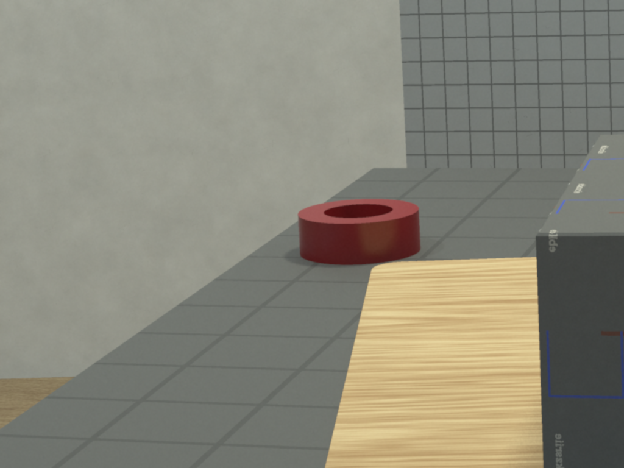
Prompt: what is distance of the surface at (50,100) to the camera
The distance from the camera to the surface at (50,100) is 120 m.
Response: Roughly 123 inches. The 120 m figure must have the wrong number or unit.

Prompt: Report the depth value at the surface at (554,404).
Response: 25 inches

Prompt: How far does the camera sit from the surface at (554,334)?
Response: 24 inches

